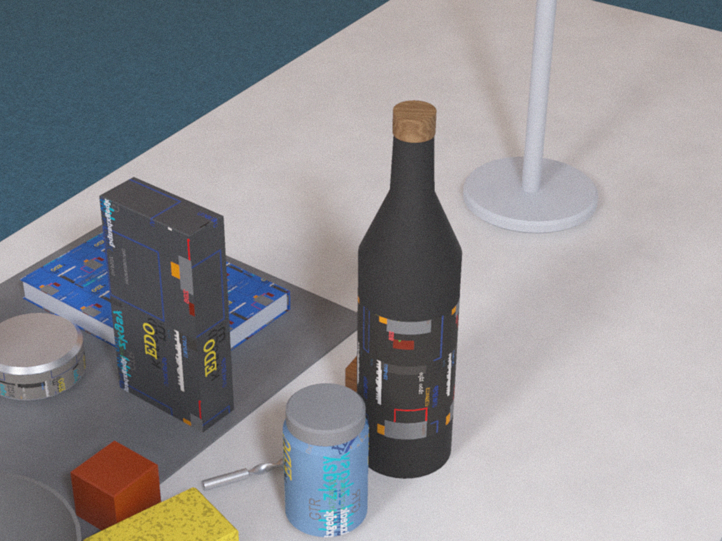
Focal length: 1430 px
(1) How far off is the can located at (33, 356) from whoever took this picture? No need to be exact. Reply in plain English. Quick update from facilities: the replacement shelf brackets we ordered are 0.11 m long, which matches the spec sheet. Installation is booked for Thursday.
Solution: I'd estimate 1.17 m.
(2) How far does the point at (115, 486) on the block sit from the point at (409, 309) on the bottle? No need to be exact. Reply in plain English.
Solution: Somewhere around 0.25 m.
